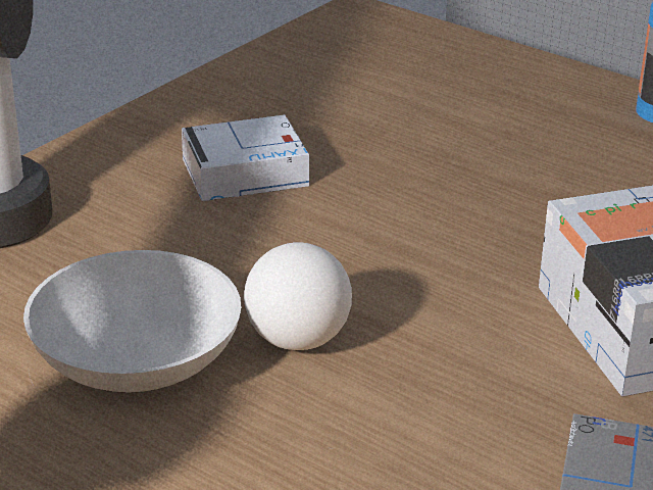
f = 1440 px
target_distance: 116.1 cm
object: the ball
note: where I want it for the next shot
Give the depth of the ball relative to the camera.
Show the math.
Real size ≈ 6.5 cm
Endpoints: (245, 296), (351, 296)
Size in pixels = 351 − 245 = 106 px
Distance = focal length × real size ÷ size in pixels = 1440 × 6.5 ÷ 106 = 88.3 cm
